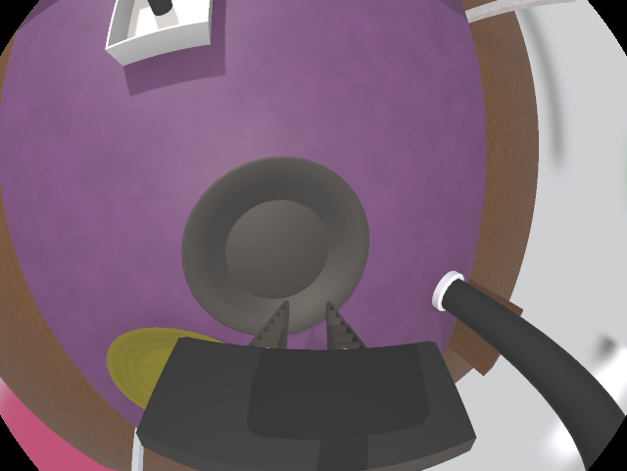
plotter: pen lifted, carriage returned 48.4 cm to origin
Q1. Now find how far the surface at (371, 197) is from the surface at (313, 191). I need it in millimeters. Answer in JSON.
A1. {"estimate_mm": 85}

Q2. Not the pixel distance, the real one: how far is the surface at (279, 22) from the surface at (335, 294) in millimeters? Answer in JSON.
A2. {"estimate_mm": 347}

